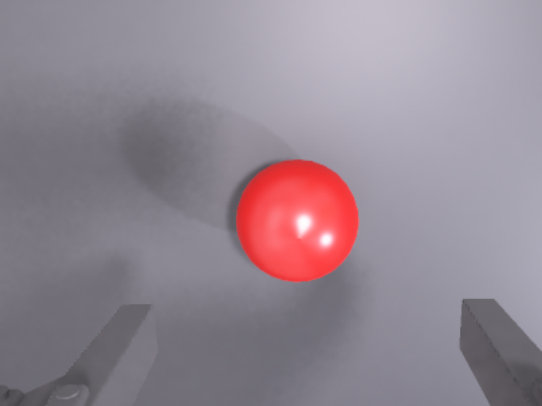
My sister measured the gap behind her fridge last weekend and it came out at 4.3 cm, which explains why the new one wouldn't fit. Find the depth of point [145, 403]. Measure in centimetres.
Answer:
Depth: 37 centimeters.
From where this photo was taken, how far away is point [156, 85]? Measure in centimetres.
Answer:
About 31.1 centimeters from the camera.
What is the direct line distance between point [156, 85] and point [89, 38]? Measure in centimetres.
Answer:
4.4 centimeters
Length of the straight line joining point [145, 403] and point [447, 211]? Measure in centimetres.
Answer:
Somewhere around 23.7 centimeters.
